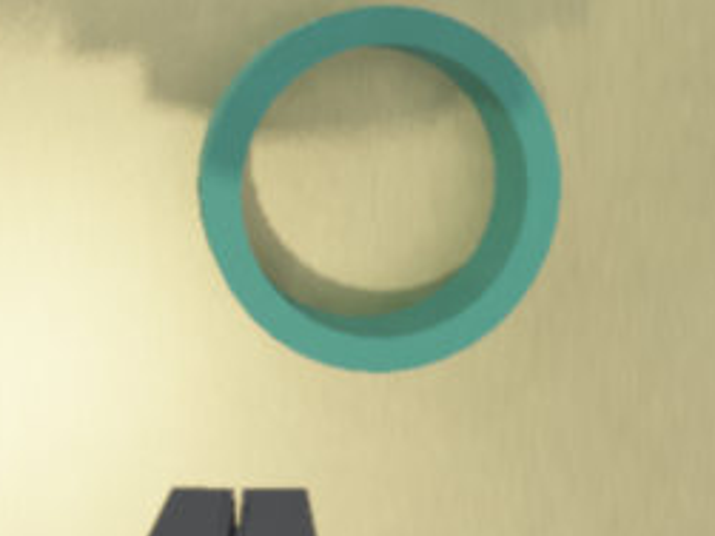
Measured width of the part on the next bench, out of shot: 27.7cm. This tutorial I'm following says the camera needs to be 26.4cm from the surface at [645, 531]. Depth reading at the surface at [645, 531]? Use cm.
30.9
